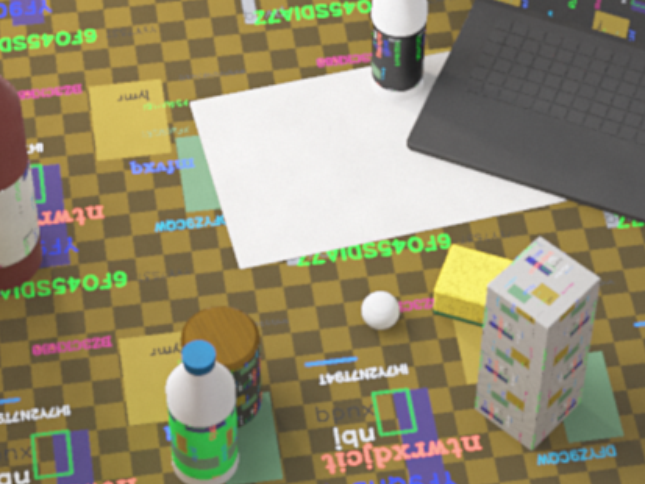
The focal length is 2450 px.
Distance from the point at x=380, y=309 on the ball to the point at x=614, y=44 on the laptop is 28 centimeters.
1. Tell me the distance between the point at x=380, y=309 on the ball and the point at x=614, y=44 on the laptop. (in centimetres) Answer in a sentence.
The distance from the point at x=380, y=309 on the ball to the point at x=614, y=44 on the laptop is 28 centimeters.
